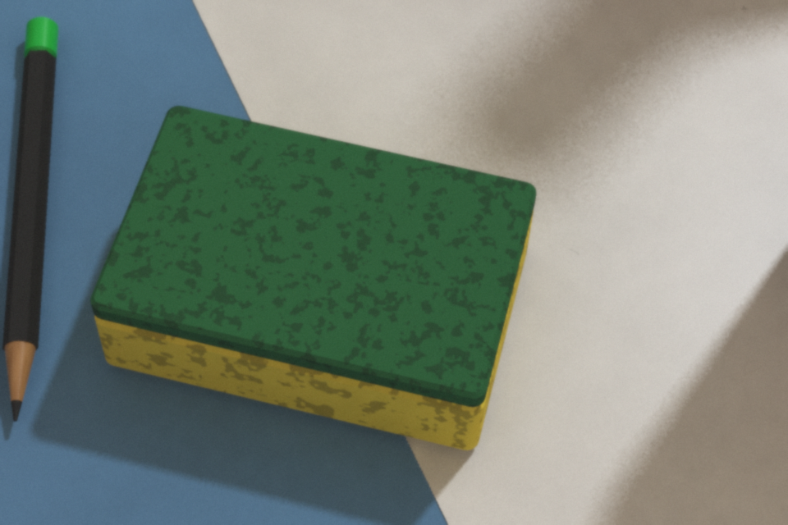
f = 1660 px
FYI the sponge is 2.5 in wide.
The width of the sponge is 2.5 in.
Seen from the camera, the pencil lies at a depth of 16 in.
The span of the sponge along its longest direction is 3.6 in.
